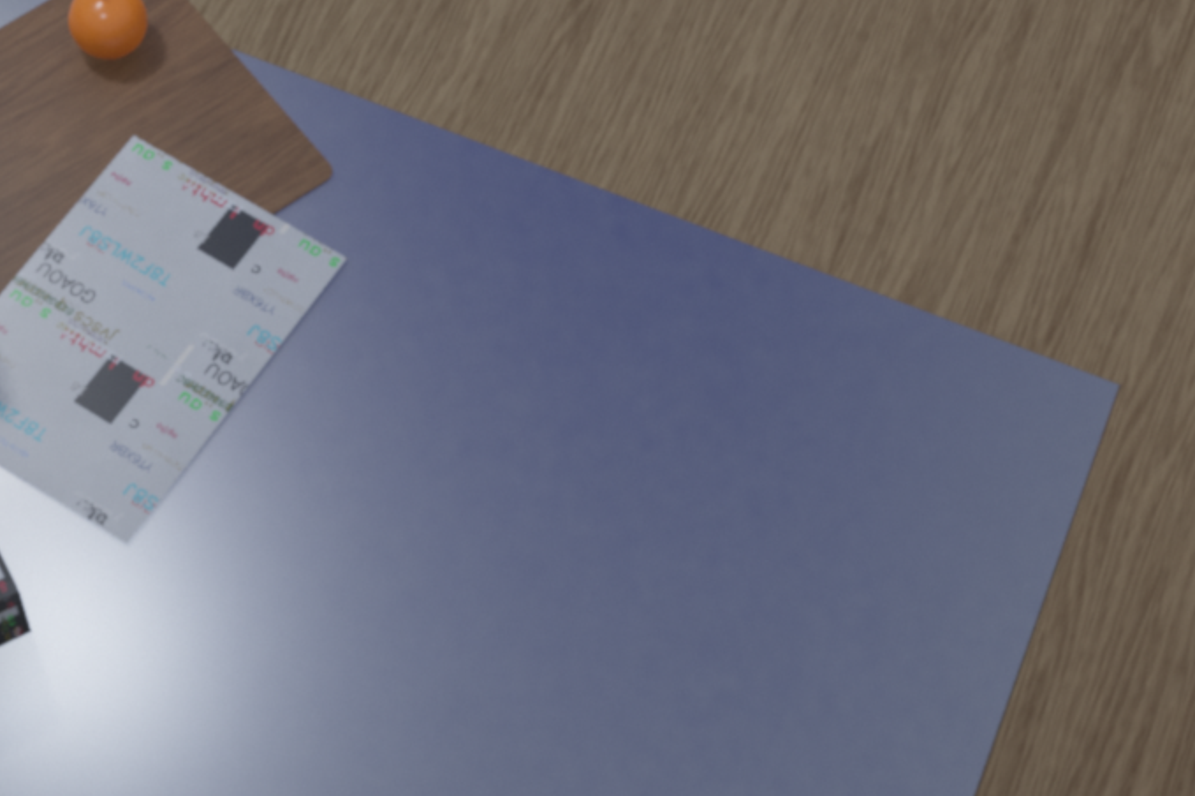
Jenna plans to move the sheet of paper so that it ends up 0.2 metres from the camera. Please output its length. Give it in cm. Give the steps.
Distance ≈ 207.0 cm
Endpoints: (17, 474), (233, 194)
Span in the image = √((233 − 17)² + (474 − 194)²) = 354 px
Focal length ≈ 2640 px
Real span = distance × span in the image / focal length = 207.0 × 354 / 2640 = 27.8 cm
